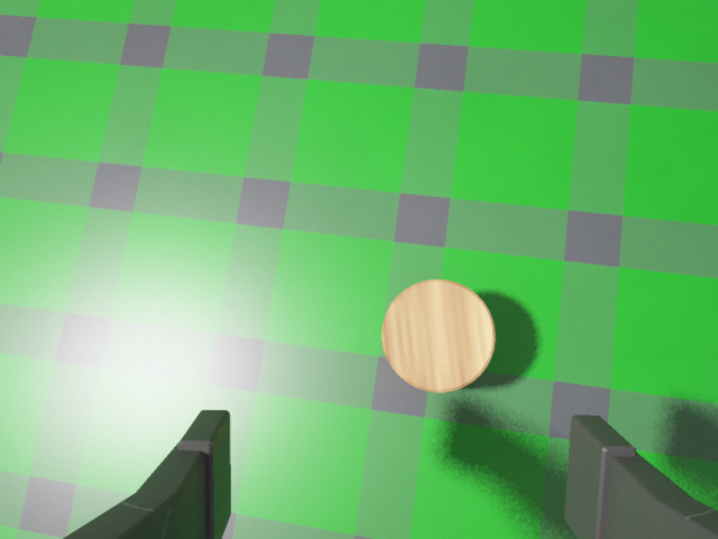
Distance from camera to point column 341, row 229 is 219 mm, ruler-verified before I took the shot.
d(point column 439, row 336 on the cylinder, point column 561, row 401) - 57 mm
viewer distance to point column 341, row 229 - 219 mm
